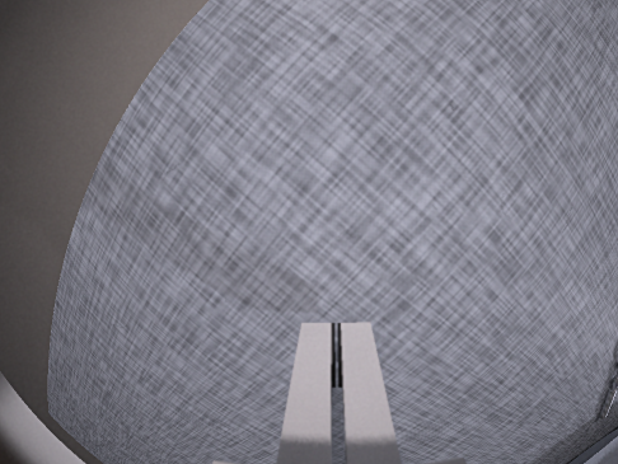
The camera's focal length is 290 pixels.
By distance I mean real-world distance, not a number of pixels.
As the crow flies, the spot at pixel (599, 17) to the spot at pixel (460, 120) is 11 centimeters.
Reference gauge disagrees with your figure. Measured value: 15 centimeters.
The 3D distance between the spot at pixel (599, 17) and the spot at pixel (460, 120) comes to 15 centimeters.
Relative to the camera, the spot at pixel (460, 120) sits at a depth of 11 centimeters.
